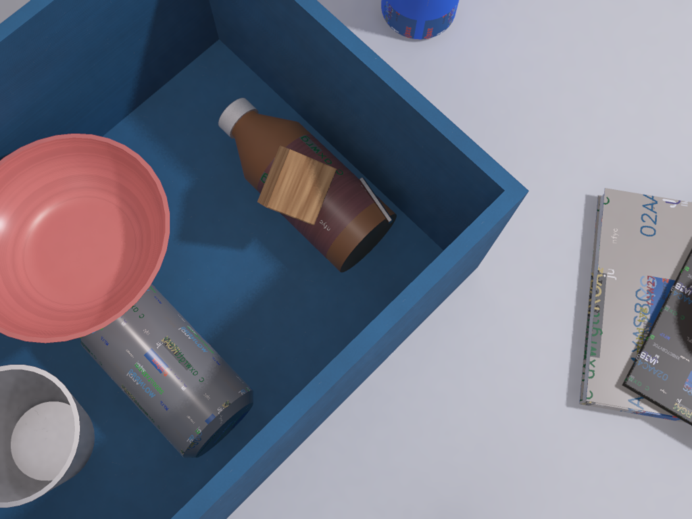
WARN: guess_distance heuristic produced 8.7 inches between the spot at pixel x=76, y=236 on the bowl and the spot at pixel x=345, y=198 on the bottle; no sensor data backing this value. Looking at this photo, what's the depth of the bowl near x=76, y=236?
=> The bowl near x=76, y=236 is at a depth of 21.9 inches.
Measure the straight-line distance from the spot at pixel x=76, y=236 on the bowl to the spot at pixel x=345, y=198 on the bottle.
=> Measured point to point, the spot at pixel x=76, y=236 on the bowl and the spot at pixel x=345, y=198 on the bottle are 7.5 inches apart.
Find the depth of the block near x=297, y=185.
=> The depth of the block near x=297, y=185 is 21.5 inches.
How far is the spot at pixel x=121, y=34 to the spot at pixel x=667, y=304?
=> The segment joining the spot at pixel x=121, y=34 and the spot at pixel x=667, y=304 has a length of 17.5 inches.
